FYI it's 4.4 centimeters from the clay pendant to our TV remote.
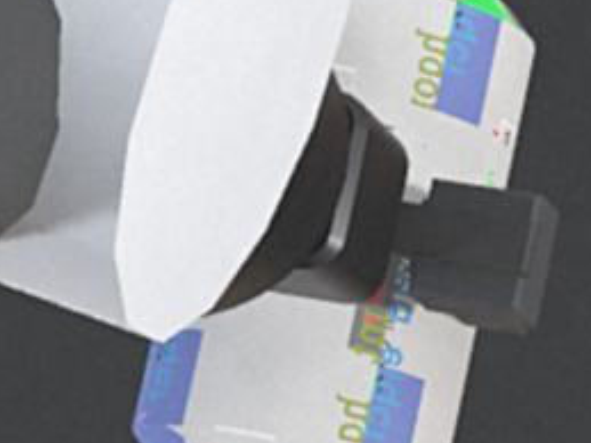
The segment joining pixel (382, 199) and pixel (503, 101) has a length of 8 centimeters.
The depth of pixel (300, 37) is 66 centimeters.
